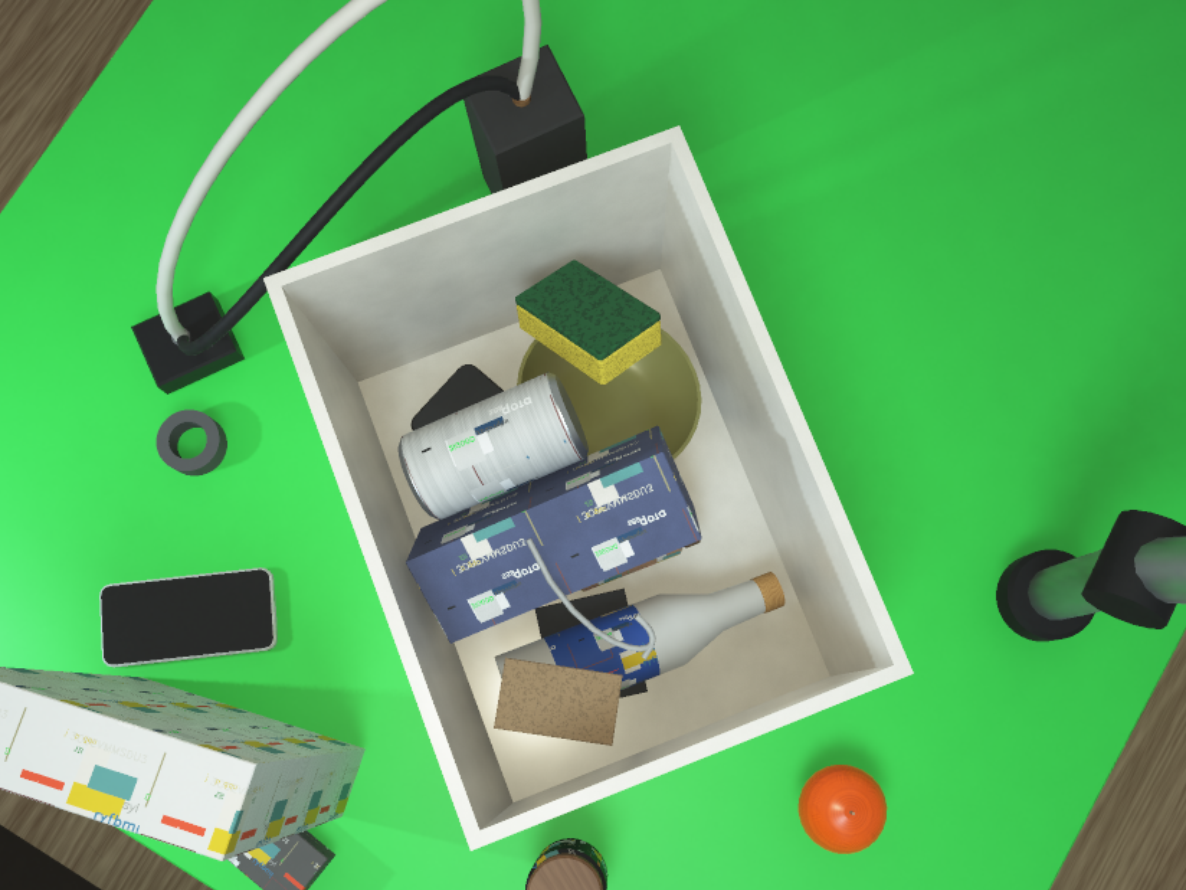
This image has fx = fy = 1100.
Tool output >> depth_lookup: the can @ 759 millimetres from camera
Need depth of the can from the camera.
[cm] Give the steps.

Distance from the camera = 75.9 cm (as stated)
No estimate is needed, so the answer is 75.9 cm.
